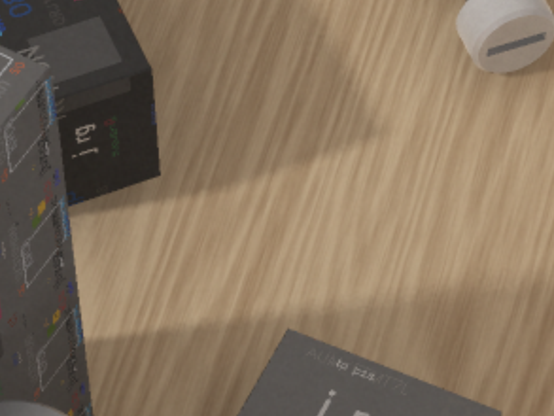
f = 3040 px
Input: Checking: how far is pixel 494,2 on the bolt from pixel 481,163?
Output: Around 2.6 in.
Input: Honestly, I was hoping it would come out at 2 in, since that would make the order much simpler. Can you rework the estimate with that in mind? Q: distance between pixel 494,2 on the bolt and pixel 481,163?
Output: Around 2.6 in.
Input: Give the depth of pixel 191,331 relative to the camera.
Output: Around 46.7 in.
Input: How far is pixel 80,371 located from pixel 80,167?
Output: Around 4.3 in.
